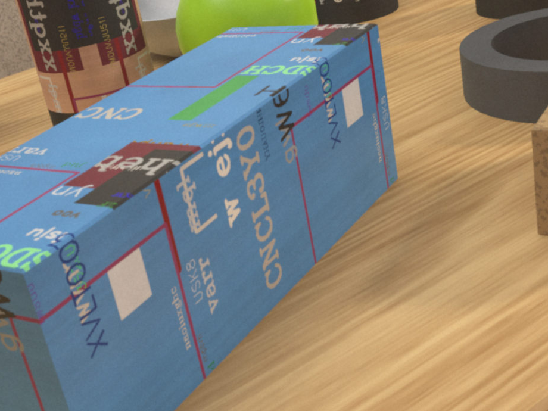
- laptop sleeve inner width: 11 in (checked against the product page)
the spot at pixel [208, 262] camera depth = 10.4 in.
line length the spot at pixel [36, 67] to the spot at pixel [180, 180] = 10.7 in.
